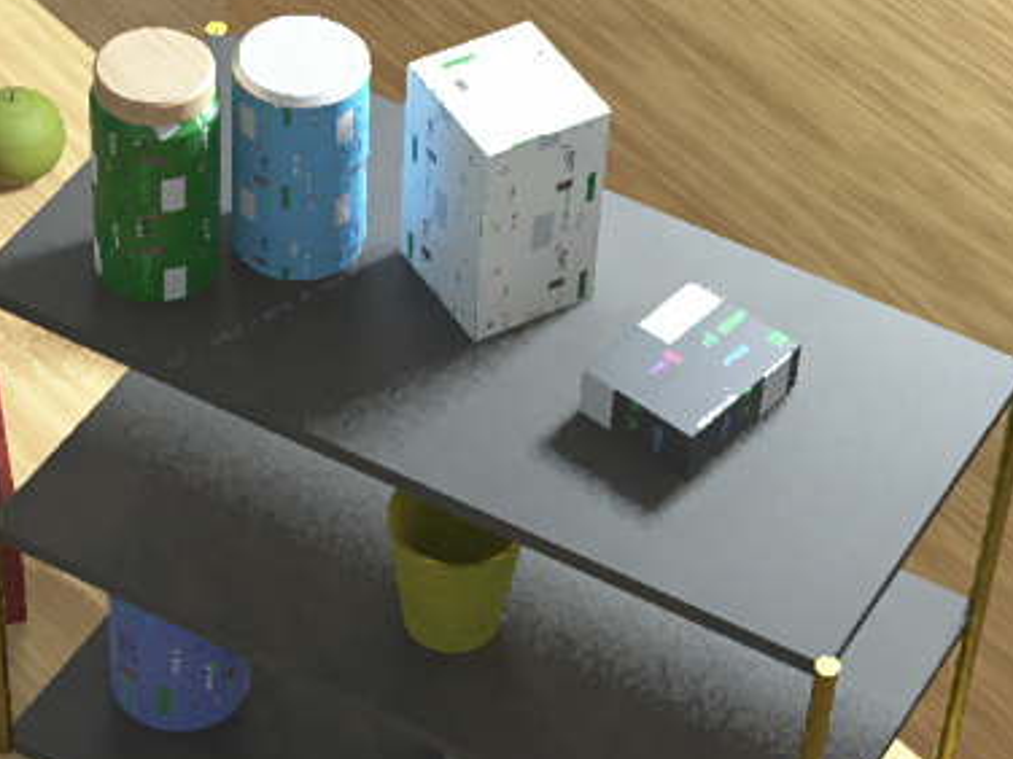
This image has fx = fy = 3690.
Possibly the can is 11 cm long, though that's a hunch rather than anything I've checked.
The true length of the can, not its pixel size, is 13 cm.
